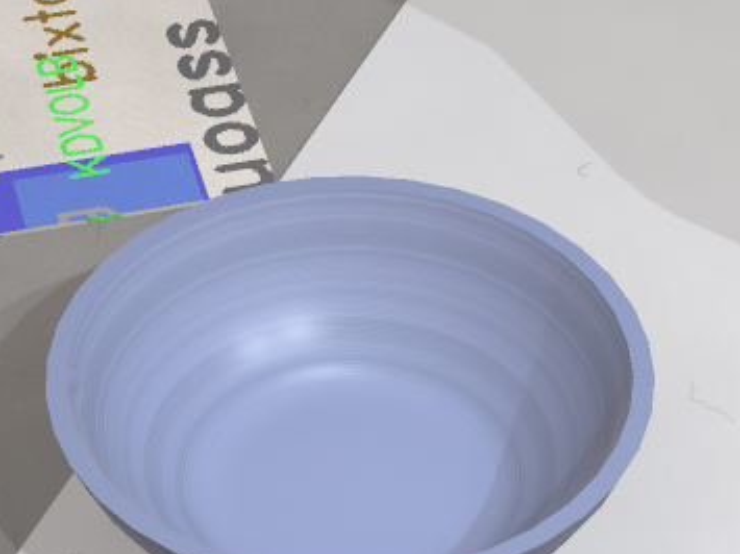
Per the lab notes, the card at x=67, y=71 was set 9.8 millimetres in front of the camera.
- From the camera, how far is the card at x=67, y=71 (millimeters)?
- 9.8 millimetres can't be right. It looks like about 534 millimetres.
